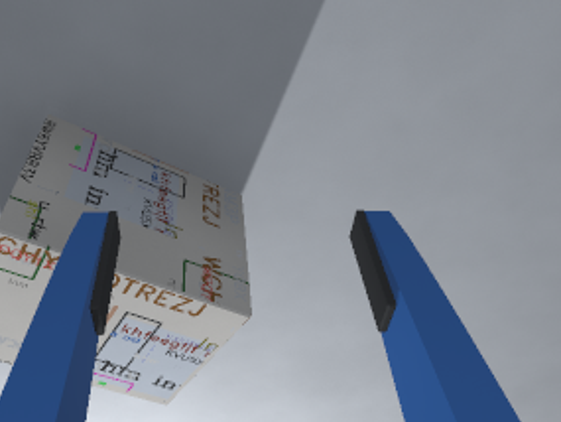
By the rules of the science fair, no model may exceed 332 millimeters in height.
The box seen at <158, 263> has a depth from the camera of 177 millimeters.
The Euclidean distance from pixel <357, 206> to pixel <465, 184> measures 49 millimeters.
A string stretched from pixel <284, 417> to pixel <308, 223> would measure 187 millimeters.
